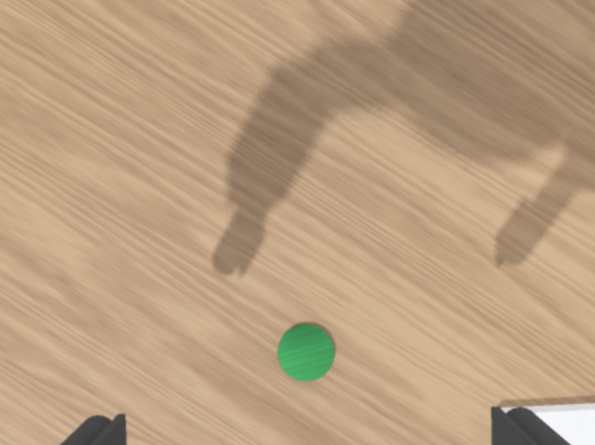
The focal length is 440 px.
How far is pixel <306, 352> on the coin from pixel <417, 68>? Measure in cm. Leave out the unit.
12.8

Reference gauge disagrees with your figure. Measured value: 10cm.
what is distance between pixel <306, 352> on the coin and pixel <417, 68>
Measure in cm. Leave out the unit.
10

